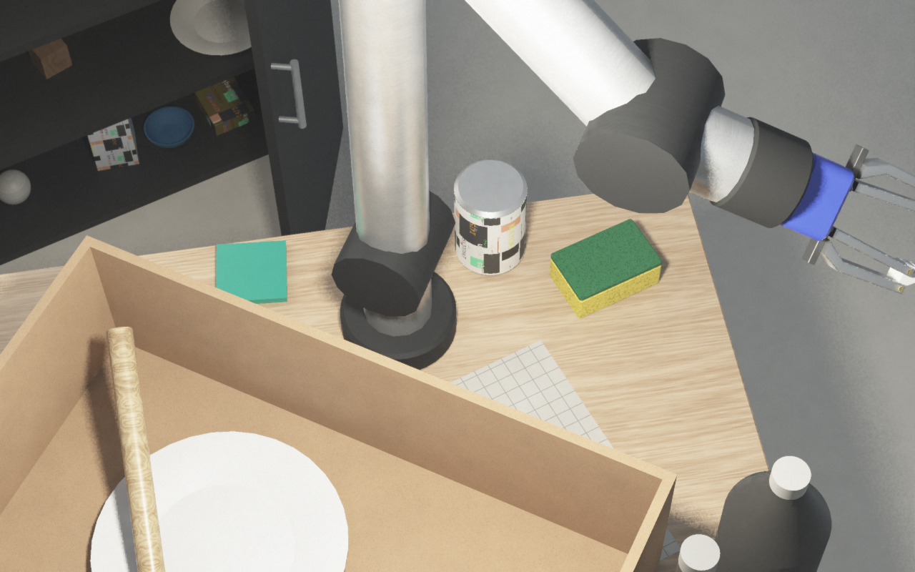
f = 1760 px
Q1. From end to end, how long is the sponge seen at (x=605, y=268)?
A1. Roughly 0.1 m.

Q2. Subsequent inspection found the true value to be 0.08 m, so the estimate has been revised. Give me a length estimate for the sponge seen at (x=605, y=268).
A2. 0.08 m end to end.

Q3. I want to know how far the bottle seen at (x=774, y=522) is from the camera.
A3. The depth is 1.06 m.

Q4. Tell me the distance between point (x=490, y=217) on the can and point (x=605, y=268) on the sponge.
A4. 0.1 m

